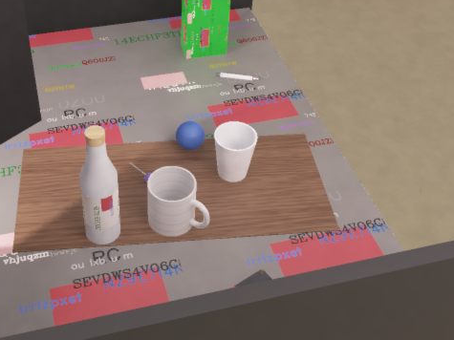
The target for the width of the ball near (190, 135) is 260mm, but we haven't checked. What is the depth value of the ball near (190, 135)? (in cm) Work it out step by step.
Actual span: about 5.3 cm
Edge pixels: (176, 135), (204, 135)
Span in pixels = 204 - 176 = 28 px
Focal length: about 660 px
Distance = focal length * actual span / span in pixels = 660 * 5.3 / 28 = 124.9 cm
